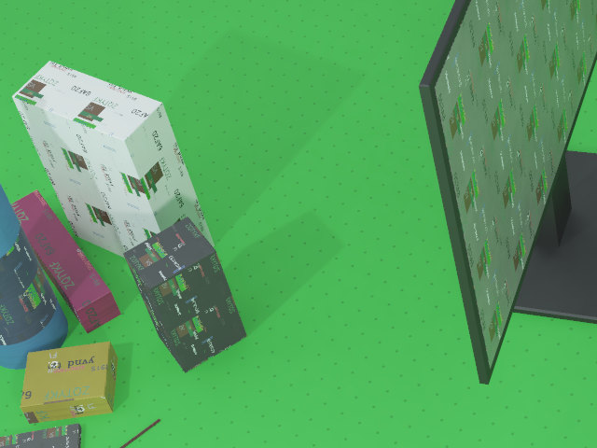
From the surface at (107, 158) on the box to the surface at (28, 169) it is 0.3 meters.
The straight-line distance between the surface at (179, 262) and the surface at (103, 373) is 0.15 meters.
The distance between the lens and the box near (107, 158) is 1.57 meters.
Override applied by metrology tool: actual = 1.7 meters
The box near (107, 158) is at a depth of 1.7 meters.
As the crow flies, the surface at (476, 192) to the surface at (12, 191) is 0.81 meters.
